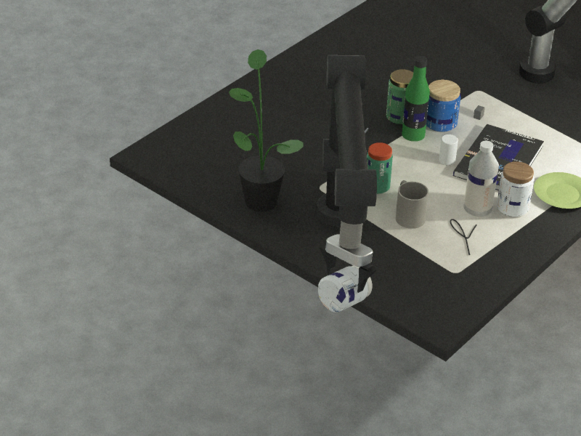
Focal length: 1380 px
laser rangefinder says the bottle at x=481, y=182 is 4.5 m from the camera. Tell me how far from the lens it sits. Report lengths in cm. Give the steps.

Distance from the camera = 450.0 cm (your figure)
No estimate is needed, so the answer is 450.0 cm.
